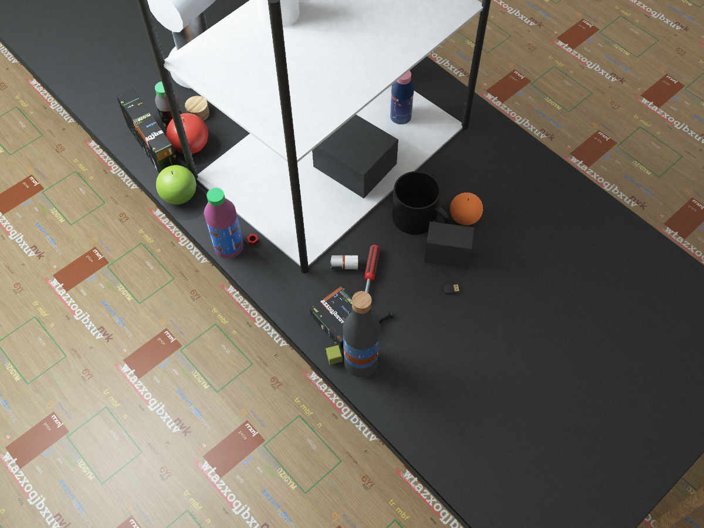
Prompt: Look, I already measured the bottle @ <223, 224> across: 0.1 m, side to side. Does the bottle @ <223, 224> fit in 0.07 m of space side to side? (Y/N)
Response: N

